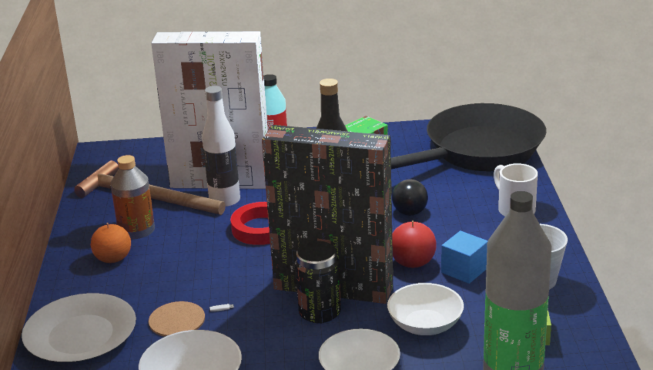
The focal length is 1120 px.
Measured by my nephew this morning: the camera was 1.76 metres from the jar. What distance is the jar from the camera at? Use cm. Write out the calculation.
Depth = 176.0 cm, as given
No estimate is needed, so the answer is 176.0 cm.
